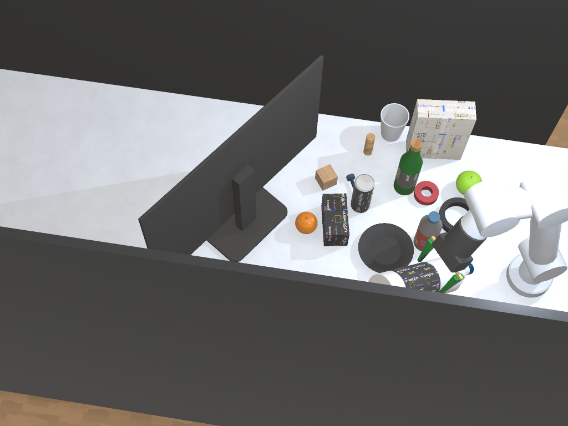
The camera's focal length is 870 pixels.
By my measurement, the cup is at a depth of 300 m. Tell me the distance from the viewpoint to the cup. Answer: Roughly 2.49 m. The 300 m figure must have the wrong number or unit.
